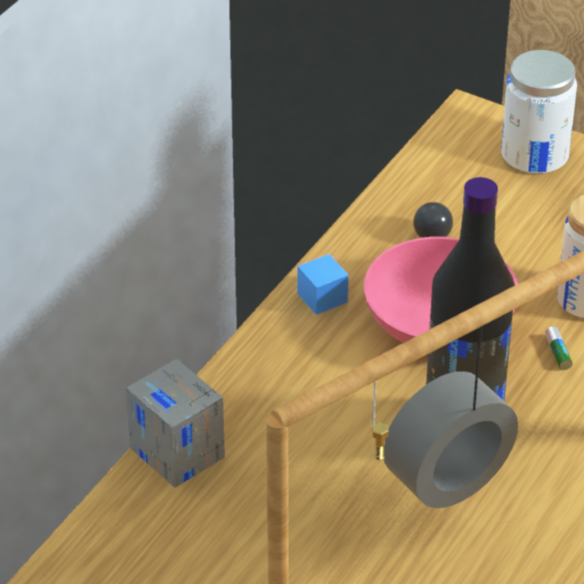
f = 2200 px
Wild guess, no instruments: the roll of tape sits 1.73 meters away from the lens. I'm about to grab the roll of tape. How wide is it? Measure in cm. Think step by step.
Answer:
Depth ≈ 189.4 cm
Opposite edges: (405, 485), (494, 393)
Apparent span = sqrt((494 - 405)^2 + (485 - 393)^2) = 128 px
True span = depth * apparent span / focal length = 189.4 * 128 / 2200 = 11.0 cm
